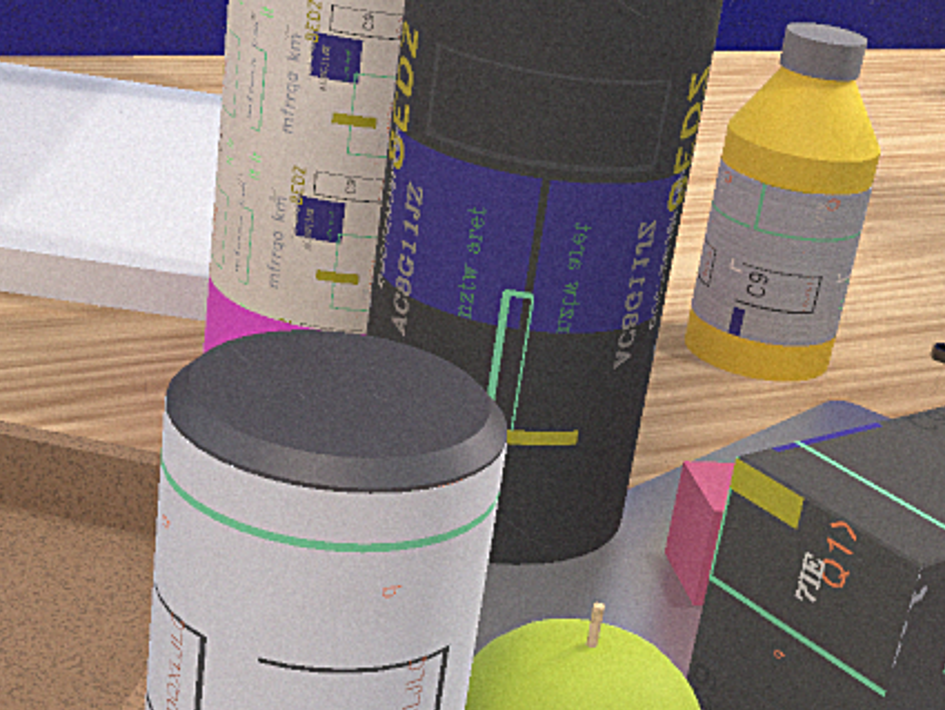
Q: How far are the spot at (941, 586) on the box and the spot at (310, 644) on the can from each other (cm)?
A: 17.2 centimetres
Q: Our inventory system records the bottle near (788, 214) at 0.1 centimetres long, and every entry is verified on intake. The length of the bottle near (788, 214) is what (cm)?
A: I think there's been a mix-up: it looks like 13.2 centimetres, not 0.1 centimetres.
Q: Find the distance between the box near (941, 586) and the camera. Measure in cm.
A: 44.6 centimetres
